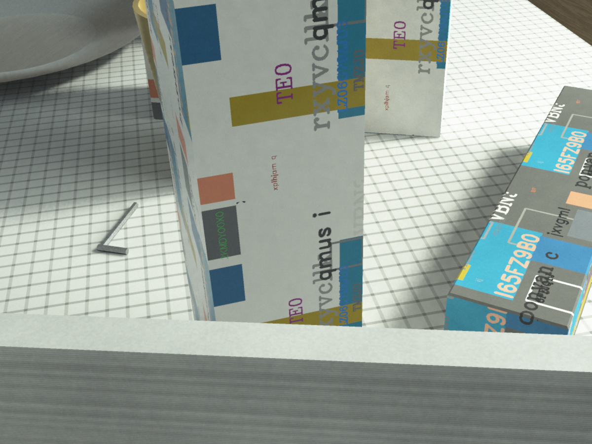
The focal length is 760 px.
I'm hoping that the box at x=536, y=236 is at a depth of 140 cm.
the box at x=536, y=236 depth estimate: 31.4 cm
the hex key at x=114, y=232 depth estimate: 39.2 cm
